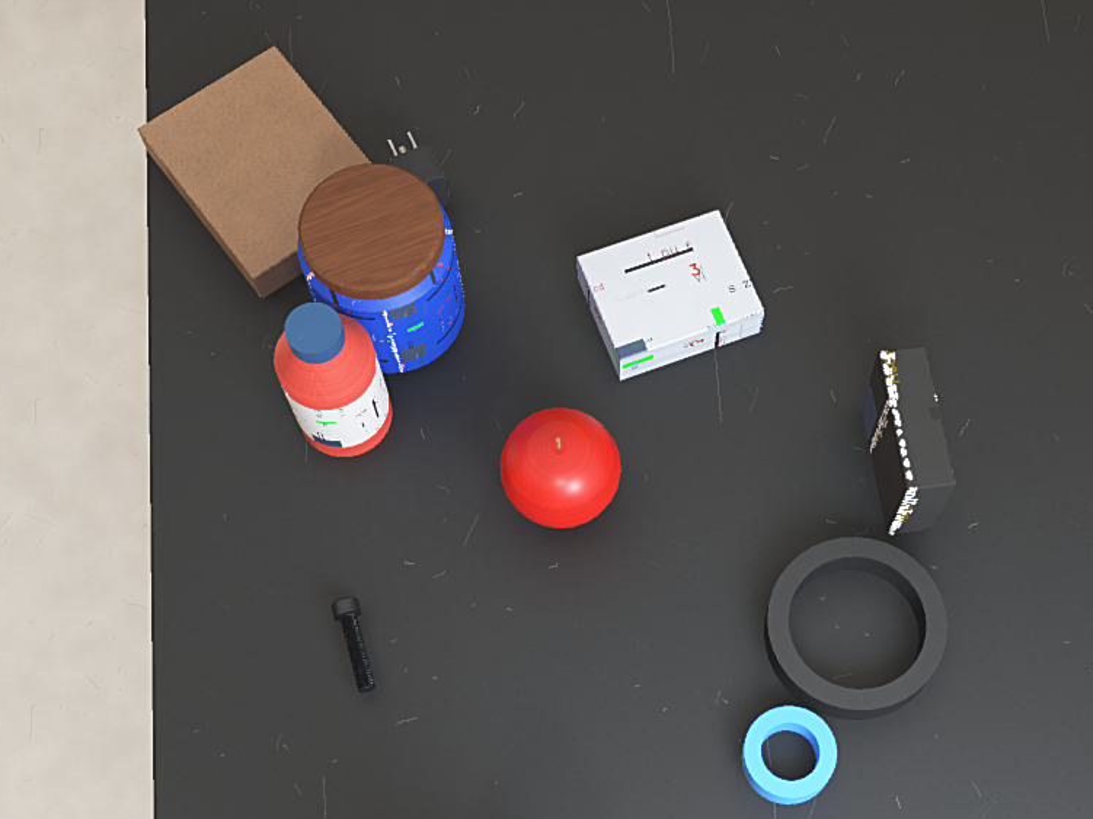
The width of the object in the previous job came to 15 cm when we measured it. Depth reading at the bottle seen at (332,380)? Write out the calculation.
Physical size ≈ 5.2 cm
Opposite edges: (285, 394), (377, 363)
Size in pixels = √((377 - 285)² + (394 - 363)²) = 97 px
Focal length ≈ 1680 px
Depth = focal length × physical size / size in pixels = 1680 × 5.2 / 97 = 90.1 cm
